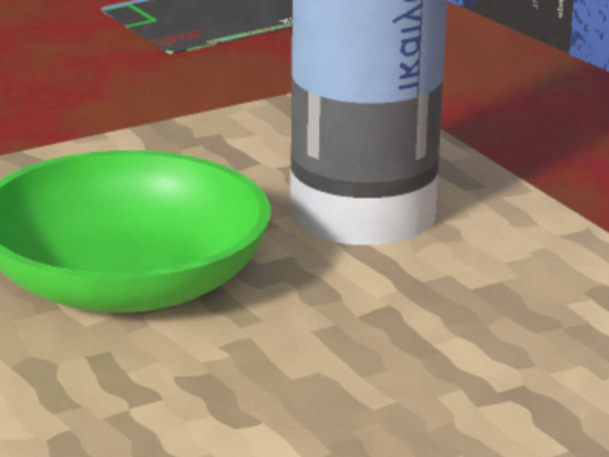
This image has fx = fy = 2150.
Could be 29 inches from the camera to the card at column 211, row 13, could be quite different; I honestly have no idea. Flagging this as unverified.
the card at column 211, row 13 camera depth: 31.6 inches
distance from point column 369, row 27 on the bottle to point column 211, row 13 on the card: 8.3 inches
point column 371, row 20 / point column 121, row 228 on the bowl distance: 3.8 inches
